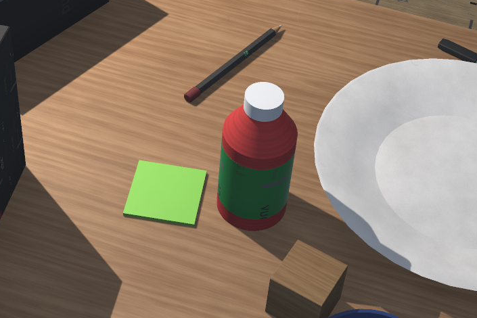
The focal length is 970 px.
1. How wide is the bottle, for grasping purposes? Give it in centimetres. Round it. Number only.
6
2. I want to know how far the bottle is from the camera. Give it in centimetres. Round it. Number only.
74
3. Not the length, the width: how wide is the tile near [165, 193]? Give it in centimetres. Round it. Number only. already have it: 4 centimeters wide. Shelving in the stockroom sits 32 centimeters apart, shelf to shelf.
4
